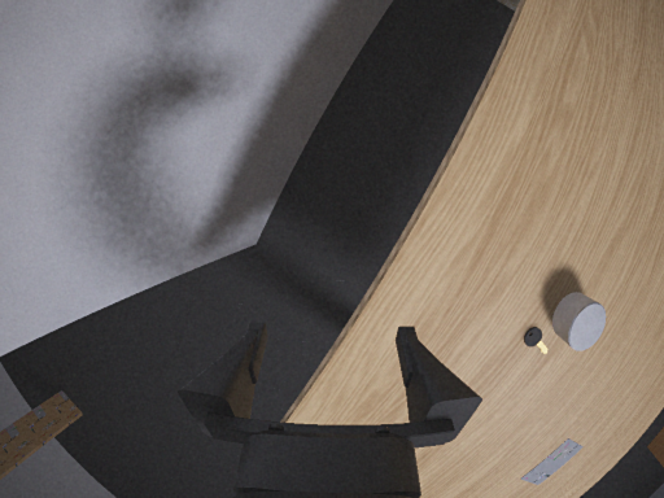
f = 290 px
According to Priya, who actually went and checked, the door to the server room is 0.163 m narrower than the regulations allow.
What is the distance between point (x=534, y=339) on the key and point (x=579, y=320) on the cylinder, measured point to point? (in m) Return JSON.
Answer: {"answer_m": 0.048}
